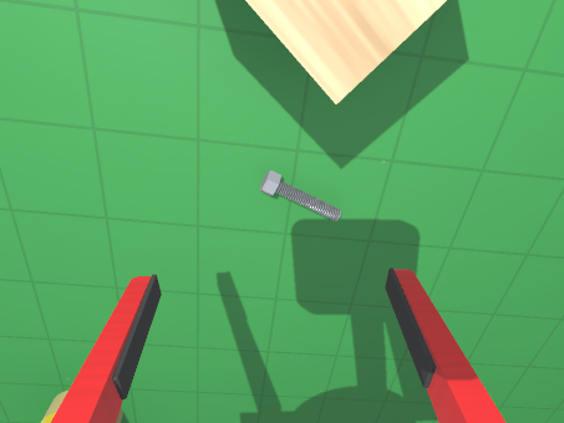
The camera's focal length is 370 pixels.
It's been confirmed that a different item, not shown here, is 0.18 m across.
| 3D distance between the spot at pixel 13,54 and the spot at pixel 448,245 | 0.201 m. |
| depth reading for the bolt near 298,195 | 0.16 m. |
